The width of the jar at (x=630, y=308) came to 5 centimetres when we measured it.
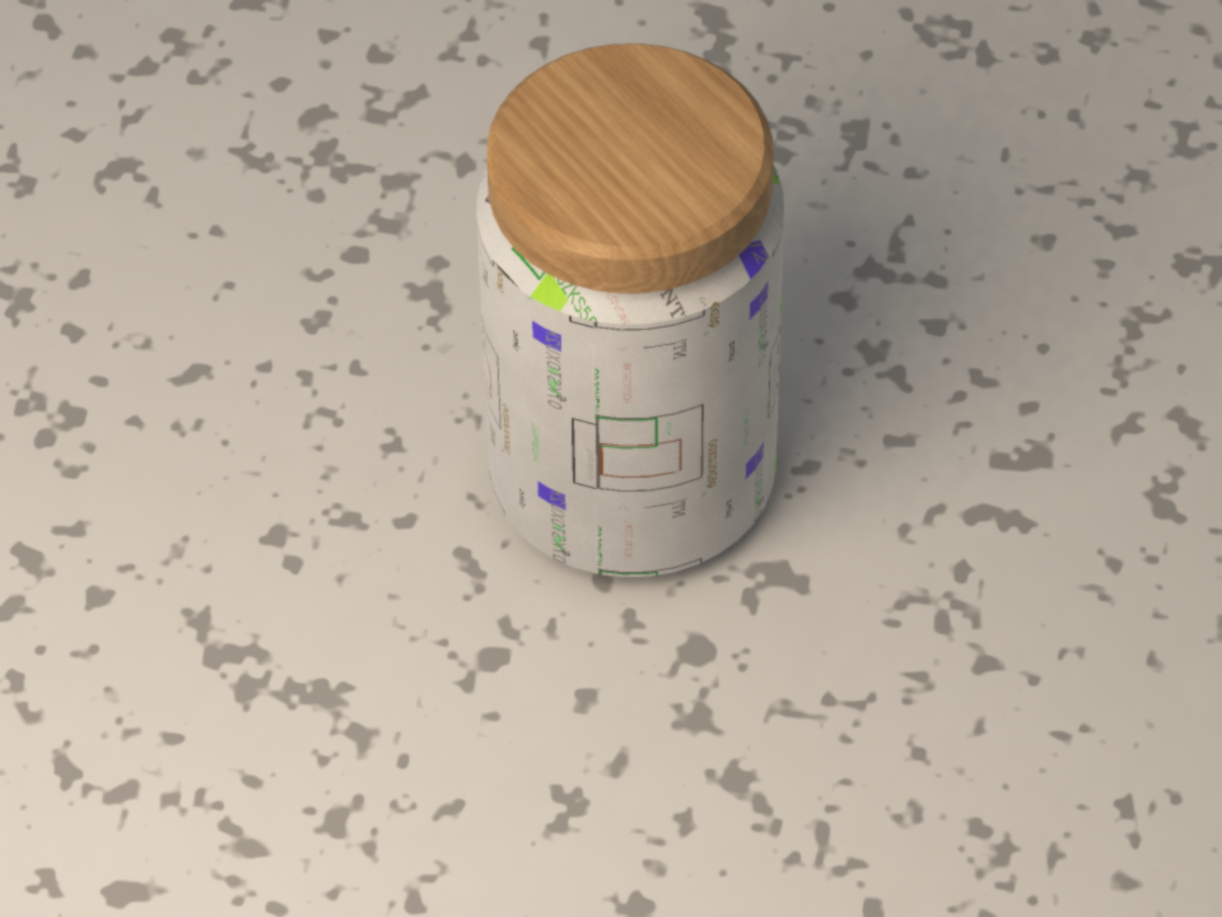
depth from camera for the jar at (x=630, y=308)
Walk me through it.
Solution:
True size = 5.0 cm (as stated)
Opposite edges: (481, 310), (780, 310)
Size in pixels = 780 - 481 = 299 px
Focal length ≈ 4710 px
Depth = focal length · true size / size in pixels = 4710 · 5.0 / 299 = 78.8 cm
